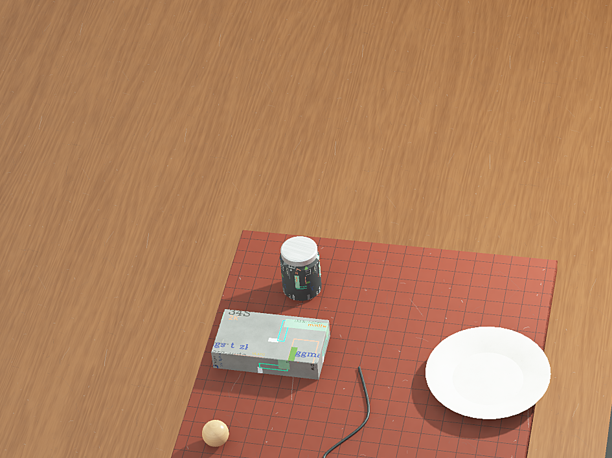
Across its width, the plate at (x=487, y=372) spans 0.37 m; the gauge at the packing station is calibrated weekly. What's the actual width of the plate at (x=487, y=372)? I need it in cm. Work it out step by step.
Real size = 37.0 cm, as given
Answer: 37.0 cm
